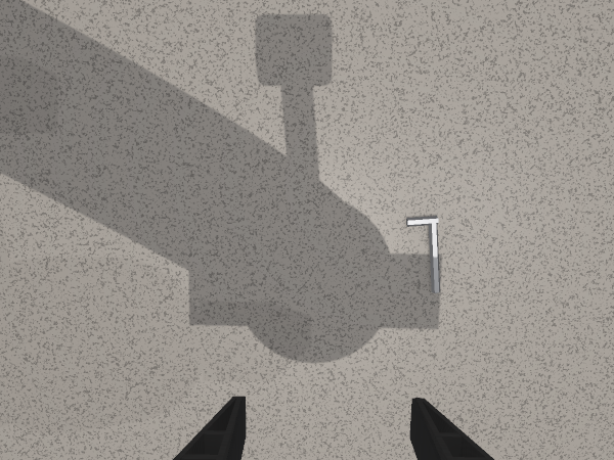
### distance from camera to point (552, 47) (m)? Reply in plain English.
Roughly 0.24 m.

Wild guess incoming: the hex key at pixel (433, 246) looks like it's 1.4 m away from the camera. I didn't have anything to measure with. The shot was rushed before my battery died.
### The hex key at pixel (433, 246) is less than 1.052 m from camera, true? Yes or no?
Yes

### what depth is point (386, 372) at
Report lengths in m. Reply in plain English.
Around 0.262 m.

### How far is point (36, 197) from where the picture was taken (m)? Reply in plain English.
Somewhere near 0.251 m.

